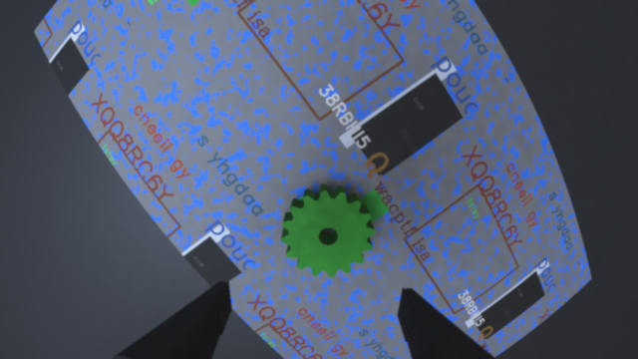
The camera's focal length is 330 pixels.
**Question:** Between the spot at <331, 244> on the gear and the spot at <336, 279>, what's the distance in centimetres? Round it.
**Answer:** 4 cm

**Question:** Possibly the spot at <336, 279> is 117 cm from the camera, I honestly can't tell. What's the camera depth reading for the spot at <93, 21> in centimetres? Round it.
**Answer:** 17 cm

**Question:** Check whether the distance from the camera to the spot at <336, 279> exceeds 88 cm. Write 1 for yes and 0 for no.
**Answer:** 0

